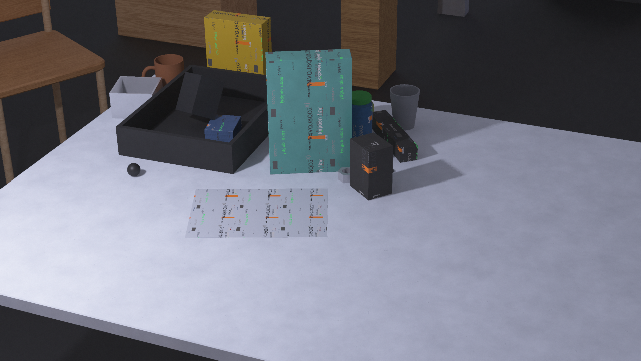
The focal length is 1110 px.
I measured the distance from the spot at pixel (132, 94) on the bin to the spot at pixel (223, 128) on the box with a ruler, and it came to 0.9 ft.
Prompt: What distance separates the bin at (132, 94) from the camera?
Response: Around 9.3 ft

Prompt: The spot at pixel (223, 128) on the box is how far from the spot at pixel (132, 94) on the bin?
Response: 0.9 ft

